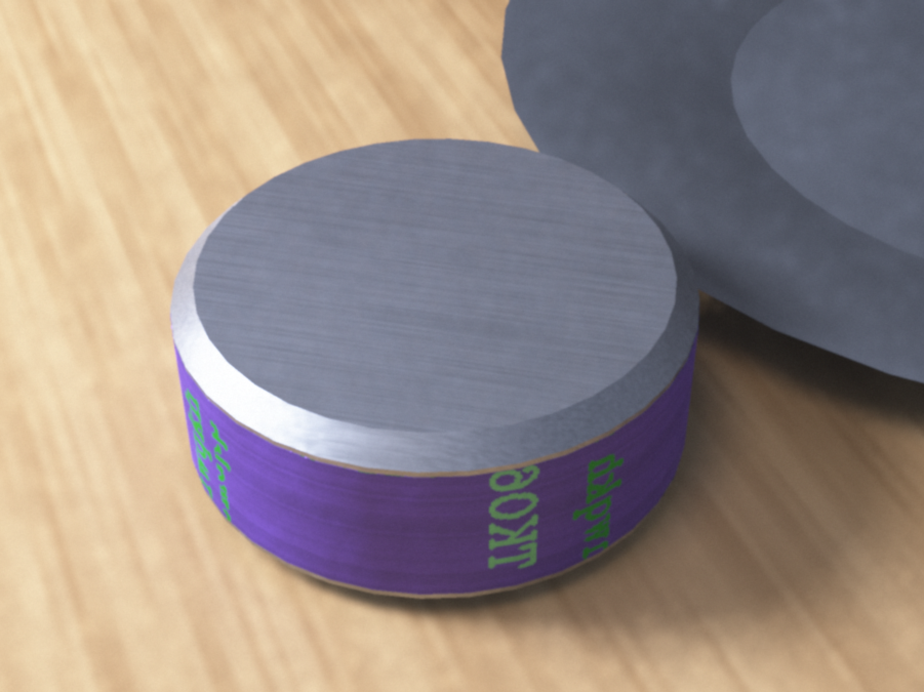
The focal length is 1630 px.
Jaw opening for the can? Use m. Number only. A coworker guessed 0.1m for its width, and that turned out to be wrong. 0.079
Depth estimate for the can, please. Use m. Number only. 0.243
